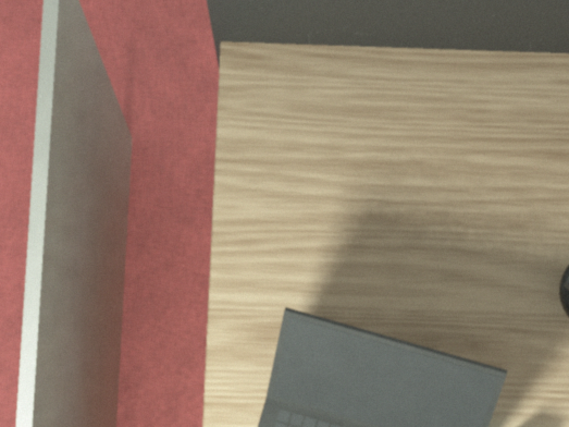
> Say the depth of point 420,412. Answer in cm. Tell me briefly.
Somewhere near 270 cm.
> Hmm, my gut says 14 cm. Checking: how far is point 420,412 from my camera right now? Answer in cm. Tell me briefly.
I'd estimate 270 cm.
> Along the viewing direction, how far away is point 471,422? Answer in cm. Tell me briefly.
I'd estimate 268 cm.
